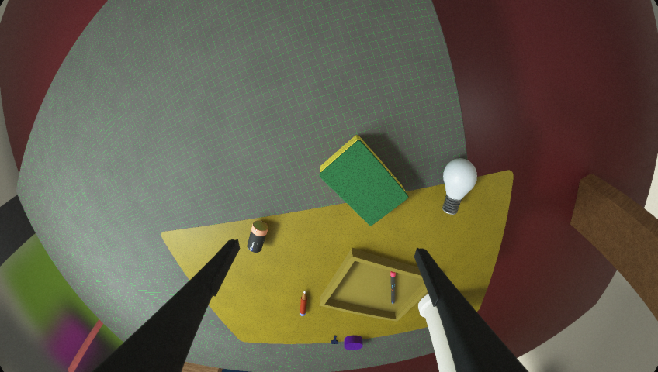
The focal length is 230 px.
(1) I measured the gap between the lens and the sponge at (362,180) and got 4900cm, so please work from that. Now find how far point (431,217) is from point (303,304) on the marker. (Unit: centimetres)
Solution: ~30.3cm
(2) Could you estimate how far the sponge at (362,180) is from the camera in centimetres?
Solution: 4900cm can't be right. It looks like about 29.3cm.
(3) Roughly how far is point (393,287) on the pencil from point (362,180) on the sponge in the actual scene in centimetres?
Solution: ~24.7cm
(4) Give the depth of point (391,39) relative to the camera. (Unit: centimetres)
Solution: ~24.9cm
